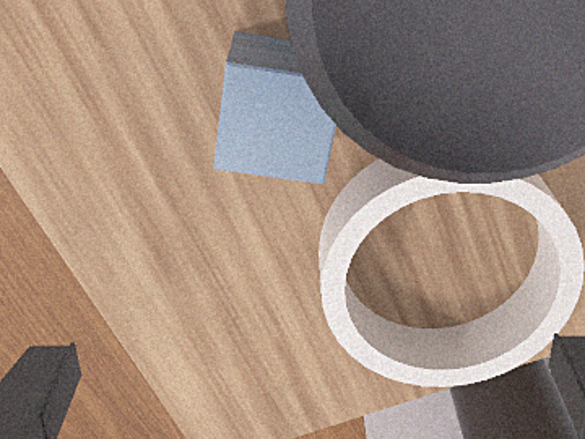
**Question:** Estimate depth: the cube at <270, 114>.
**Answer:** about 20.4 cm

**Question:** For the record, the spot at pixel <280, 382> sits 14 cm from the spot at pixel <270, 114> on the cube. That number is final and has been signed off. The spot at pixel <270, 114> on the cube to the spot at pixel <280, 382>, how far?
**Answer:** 14 cm

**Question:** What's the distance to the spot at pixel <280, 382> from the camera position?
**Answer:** about 30.3 cm

